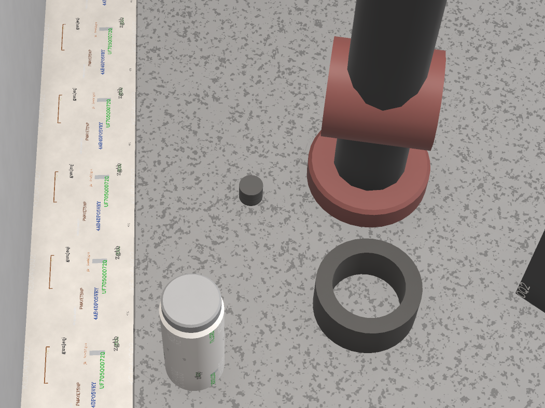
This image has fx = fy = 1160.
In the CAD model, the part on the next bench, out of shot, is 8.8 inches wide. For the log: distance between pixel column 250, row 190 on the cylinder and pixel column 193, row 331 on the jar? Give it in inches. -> 10.3
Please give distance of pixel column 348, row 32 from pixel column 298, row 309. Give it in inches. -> 15.2
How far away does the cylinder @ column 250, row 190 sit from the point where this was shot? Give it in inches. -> 50.6
